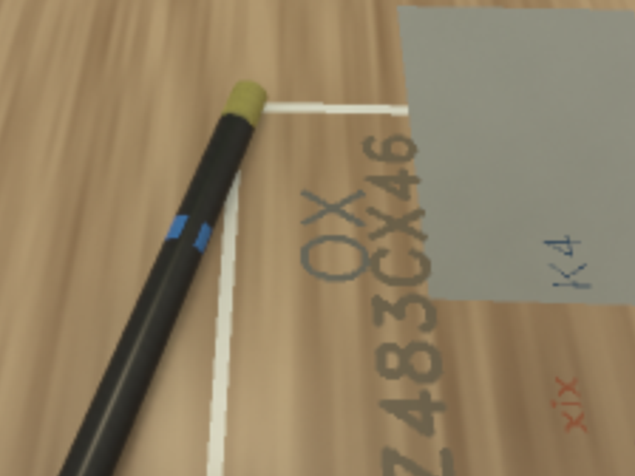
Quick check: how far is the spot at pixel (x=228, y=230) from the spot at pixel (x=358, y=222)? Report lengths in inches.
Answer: 1 in
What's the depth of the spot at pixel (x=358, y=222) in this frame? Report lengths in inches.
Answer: 6 in
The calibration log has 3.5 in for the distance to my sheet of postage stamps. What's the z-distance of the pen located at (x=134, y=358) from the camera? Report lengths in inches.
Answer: 5 in
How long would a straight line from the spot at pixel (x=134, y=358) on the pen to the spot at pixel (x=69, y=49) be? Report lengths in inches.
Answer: 4 in
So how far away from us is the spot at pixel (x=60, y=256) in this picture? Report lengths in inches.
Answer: 6 in
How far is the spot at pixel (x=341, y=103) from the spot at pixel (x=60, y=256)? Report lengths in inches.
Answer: 3 in
